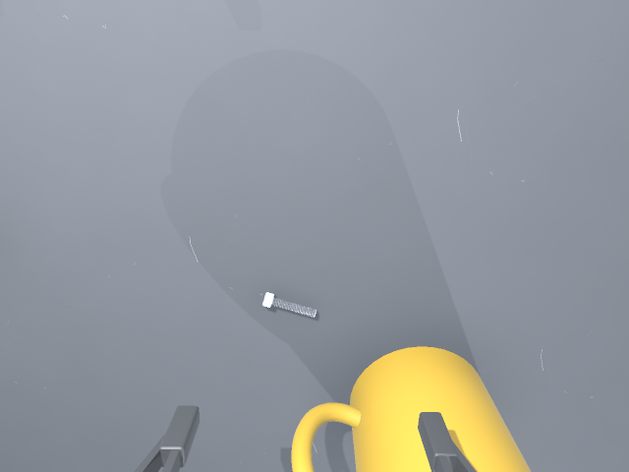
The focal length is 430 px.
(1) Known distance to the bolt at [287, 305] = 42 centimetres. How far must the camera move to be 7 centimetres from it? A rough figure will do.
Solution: 35 centimetres
